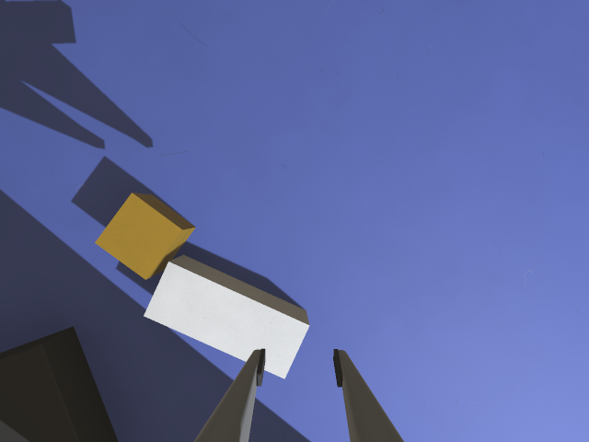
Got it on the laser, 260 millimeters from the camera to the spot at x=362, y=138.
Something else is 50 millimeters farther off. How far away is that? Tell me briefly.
That would be 310 millimeters.
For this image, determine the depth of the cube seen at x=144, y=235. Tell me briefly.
The cube seen at x=144, y=235 has a depth from the camera of 224 millimeters.
